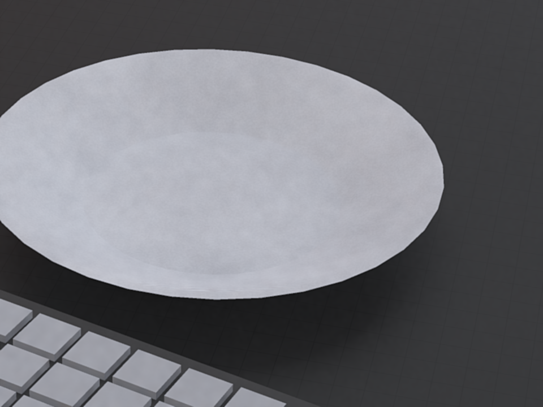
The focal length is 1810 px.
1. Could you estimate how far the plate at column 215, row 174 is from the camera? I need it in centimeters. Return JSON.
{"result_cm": 70.5}
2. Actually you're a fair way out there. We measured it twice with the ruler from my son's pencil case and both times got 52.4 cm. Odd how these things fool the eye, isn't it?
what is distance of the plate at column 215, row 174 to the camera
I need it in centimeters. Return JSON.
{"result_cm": 52.4}
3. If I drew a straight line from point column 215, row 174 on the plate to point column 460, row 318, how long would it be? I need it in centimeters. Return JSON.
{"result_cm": 9}
